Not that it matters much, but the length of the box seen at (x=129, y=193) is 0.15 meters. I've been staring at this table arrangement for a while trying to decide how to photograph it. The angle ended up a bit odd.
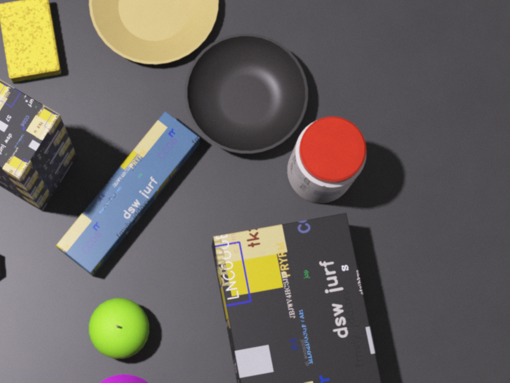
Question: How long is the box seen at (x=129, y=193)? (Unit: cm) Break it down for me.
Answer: Actual size ~ 15.0 cm (your figure)
Answer: 15.0 cm
